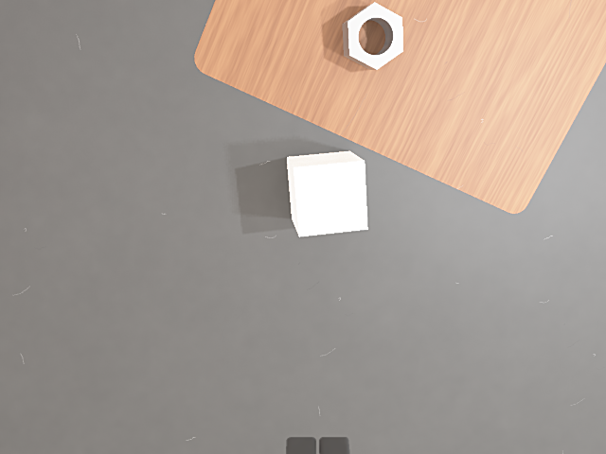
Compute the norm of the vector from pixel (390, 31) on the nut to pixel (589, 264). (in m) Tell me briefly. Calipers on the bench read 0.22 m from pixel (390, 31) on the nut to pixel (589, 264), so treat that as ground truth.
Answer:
I'll go with the given 0.22 m.
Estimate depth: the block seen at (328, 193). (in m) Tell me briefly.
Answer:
That's 0.308 m.
